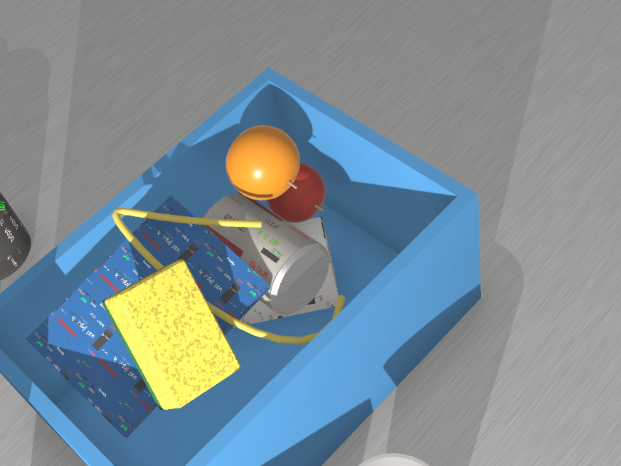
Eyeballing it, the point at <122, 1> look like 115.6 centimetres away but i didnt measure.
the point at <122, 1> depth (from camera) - 131.1 centimetres
